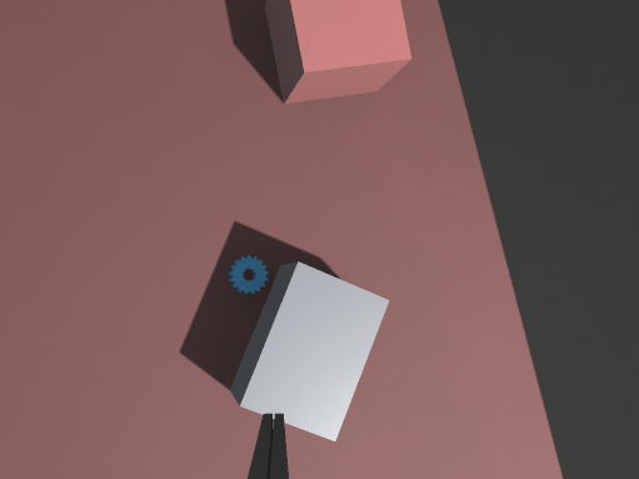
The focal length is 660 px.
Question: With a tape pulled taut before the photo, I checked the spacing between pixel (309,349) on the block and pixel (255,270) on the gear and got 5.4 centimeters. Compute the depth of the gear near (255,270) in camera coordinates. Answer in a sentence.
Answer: The camera is separated from the gear near (255,270) by 32.5 centimeters.

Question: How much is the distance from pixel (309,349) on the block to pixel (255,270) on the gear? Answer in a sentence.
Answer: Pixel (309,349) on the block and pixel (255,270) on the gear are 5.4 centimeters apart.

